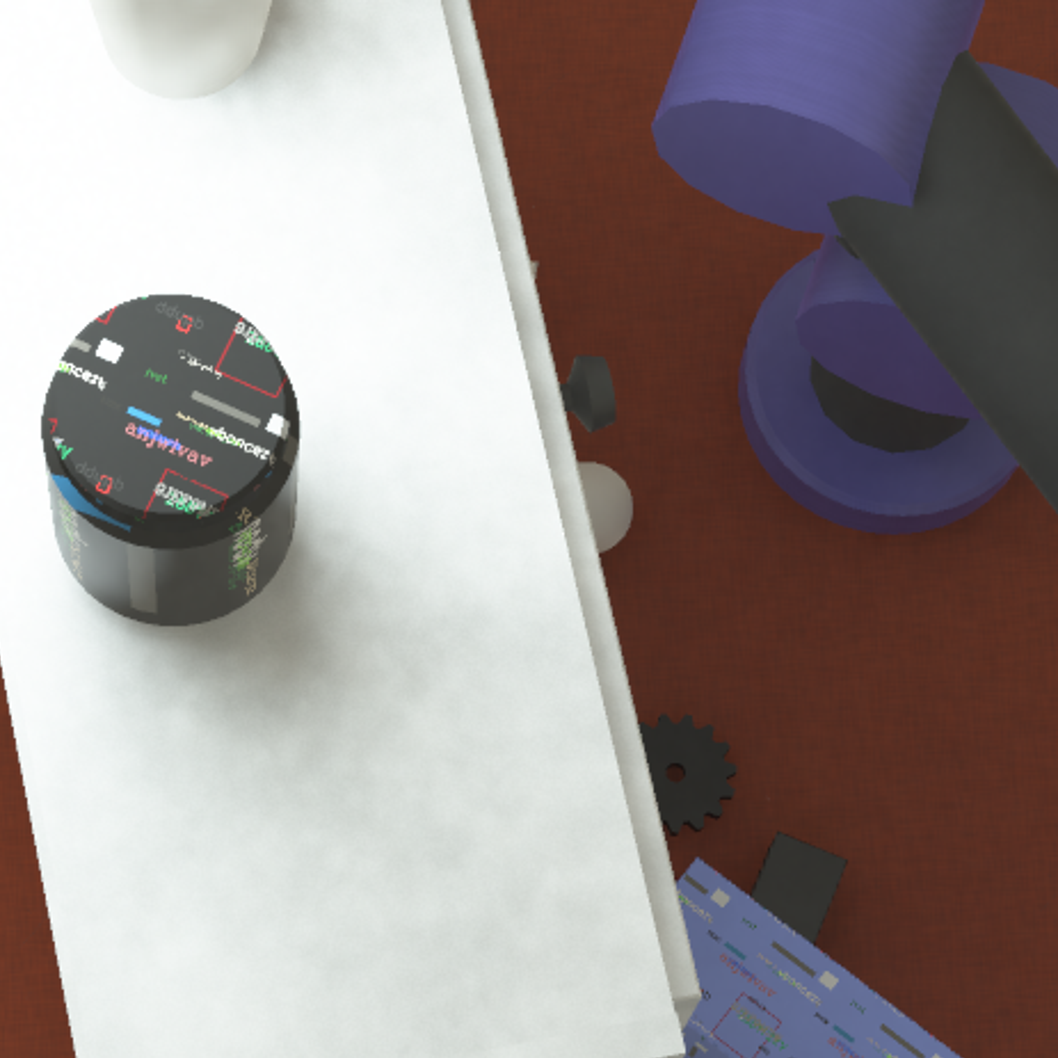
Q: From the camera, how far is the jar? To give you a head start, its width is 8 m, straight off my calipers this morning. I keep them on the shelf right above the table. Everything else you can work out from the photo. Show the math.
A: 8 m can't be right, so I'll go by the picture.
Actual span ≈ 7.8 cm
Endpoints: (44, 459), (298, 459)
Span in pixels = 298 − 44 = 254 px
Focal length ≈ 4090 px
Distance from the camera = focal length × actual span ÷ span in pixels = 4090 × 7.8 ÷ 254 = 125.6 cm
